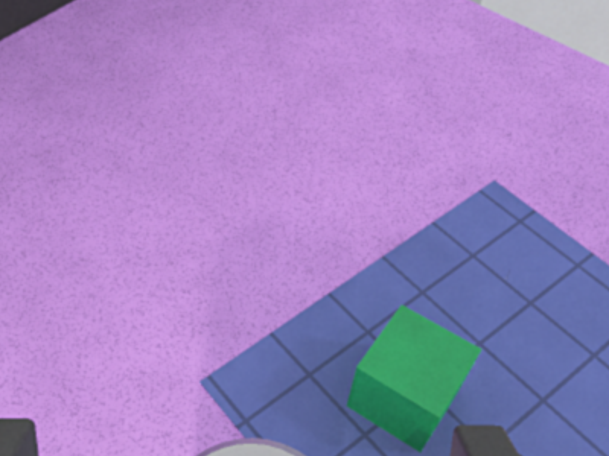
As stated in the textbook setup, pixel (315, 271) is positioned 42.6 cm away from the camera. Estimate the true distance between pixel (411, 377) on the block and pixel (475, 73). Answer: 30.2 cm
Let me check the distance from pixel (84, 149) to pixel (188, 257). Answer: 12.3 cm
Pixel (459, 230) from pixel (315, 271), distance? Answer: 9.8 cm
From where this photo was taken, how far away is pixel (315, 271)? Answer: 42.6 cm
